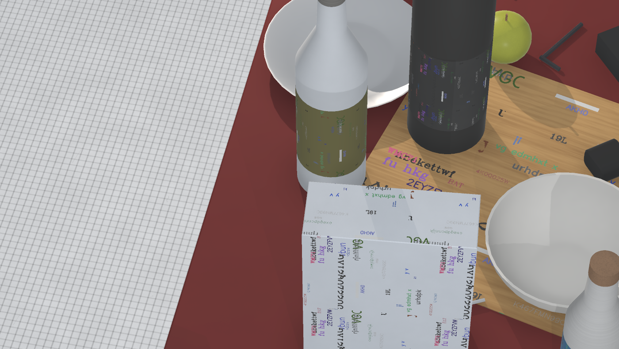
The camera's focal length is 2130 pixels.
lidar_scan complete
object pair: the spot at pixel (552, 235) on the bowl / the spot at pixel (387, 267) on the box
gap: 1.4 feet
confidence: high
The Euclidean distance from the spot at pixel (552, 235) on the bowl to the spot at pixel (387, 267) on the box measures 1.4 feet.
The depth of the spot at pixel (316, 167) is 10.4 feet.
